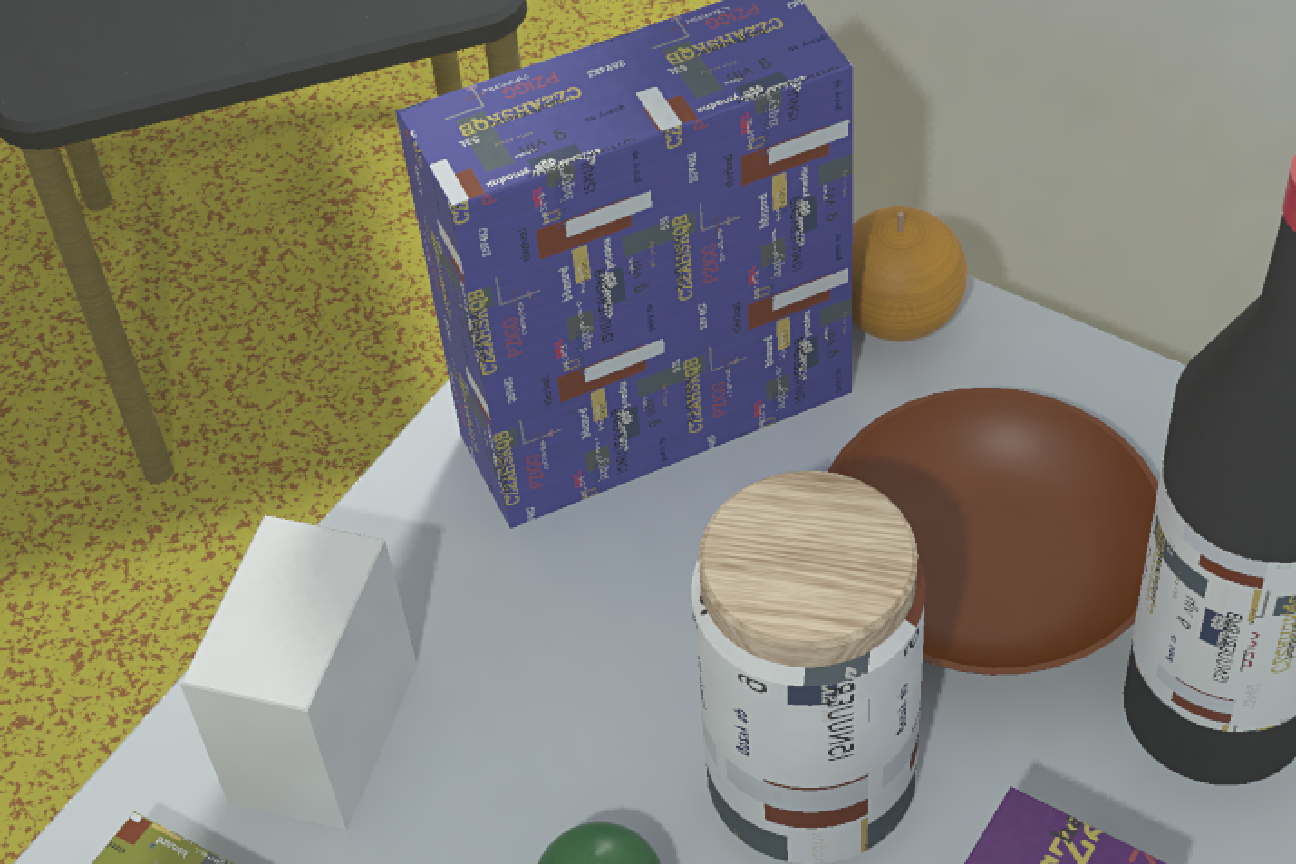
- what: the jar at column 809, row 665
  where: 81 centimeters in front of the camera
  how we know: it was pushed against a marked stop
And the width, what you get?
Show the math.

Depth = 81.0 cm (your figure)
Endpoints: (698, 667), (921, 667)
Size in pixels = 921 - 698 = 223 px
Focal length ≈ 2300 px
Real size = depth × size in pixels / focal length = 81.0 × 223 / 2300 = 7.9 cm
